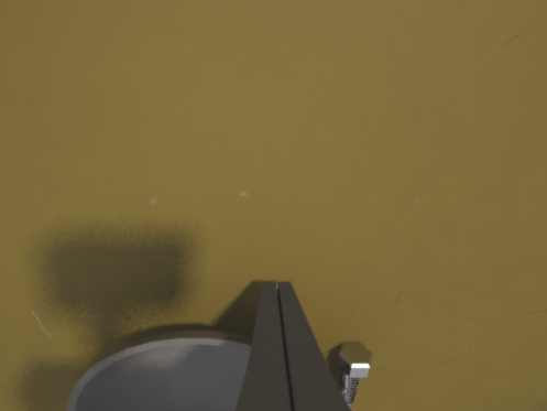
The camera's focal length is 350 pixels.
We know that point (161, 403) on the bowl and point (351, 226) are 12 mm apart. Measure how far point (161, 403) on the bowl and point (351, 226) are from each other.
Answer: That 12 mm doesn't fit this picture. I'd estimate 12.1 cm.
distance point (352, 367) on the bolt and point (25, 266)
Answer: 13.1 cm
